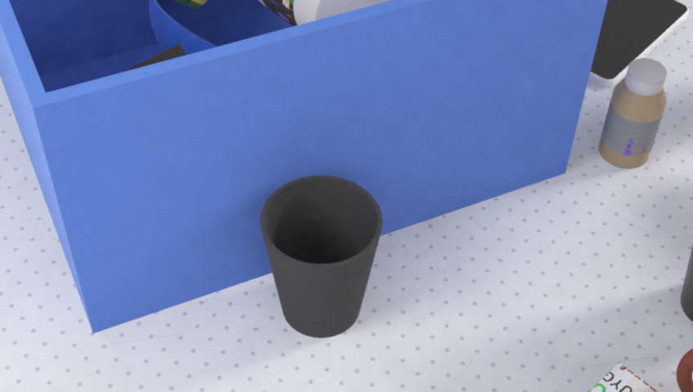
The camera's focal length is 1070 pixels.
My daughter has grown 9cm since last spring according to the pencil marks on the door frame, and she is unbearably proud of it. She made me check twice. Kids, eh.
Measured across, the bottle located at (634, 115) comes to 4cm.
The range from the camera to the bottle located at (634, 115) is 85cm.
